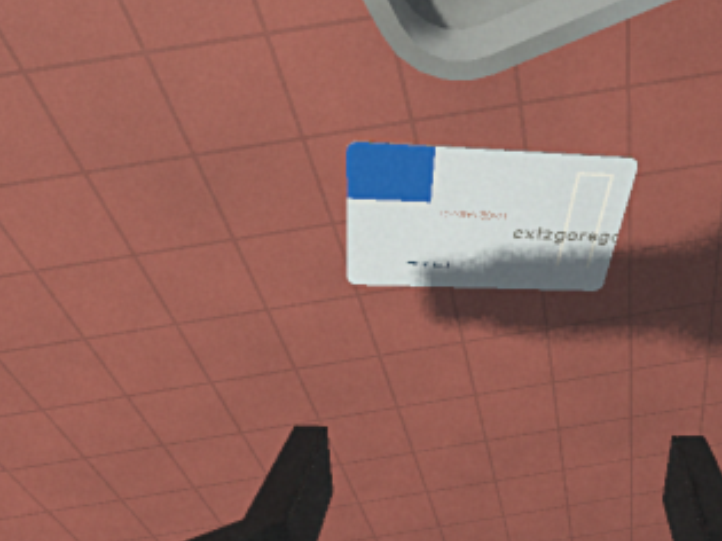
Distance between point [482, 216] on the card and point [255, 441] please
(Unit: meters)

0.139

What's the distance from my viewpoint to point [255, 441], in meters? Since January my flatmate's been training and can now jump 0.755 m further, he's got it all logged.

0.289

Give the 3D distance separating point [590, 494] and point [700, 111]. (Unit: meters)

0.2

